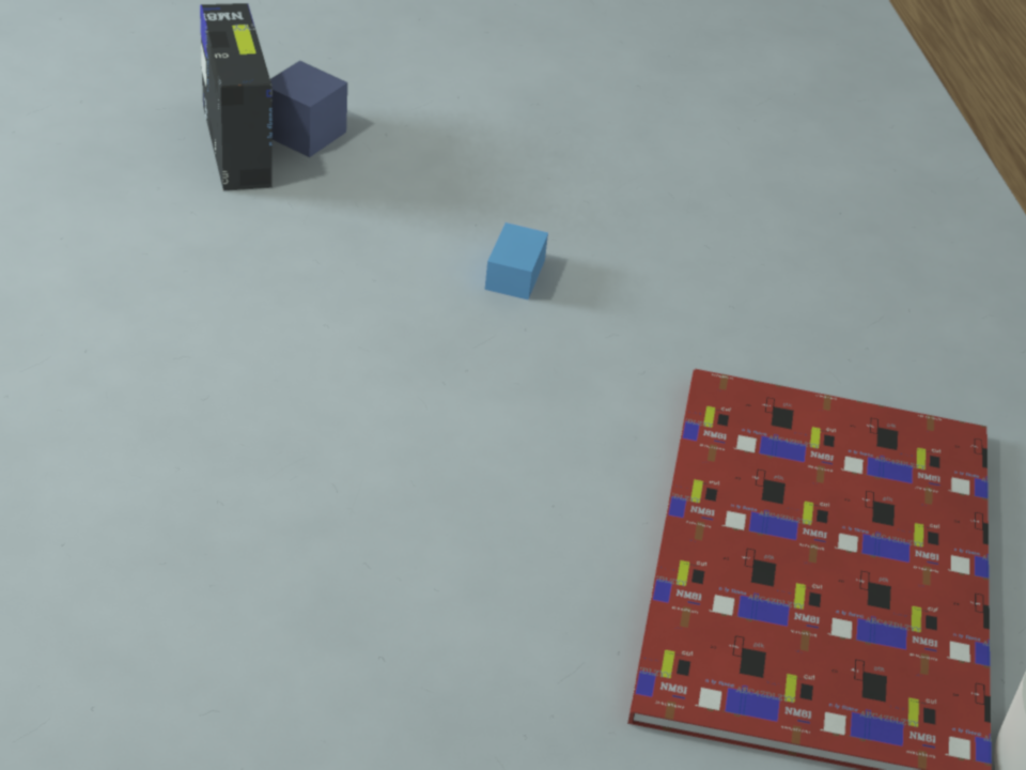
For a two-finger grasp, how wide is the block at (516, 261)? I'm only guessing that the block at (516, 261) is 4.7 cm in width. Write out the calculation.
Depth ~ 101.9 cm
Endpoints: (491, 255), (541, 267)
Apparent size = sqrt((541 - 491)**2 + (267 - 255)**2) = 51 px
Focal length ~ 1770 px
Physical size = depth * apparent size / focal length = 101.9 * 51 / 1770 = 2.9 cm
